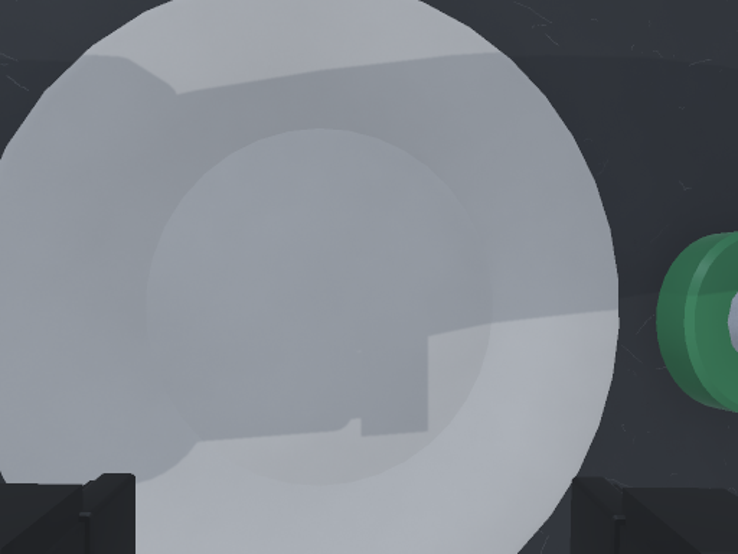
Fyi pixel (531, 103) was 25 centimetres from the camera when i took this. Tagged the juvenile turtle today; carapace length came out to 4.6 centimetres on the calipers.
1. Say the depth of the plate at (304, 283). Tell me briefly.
23.5 centimetres.
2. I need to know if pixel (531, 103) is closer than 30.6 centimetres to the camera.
yes
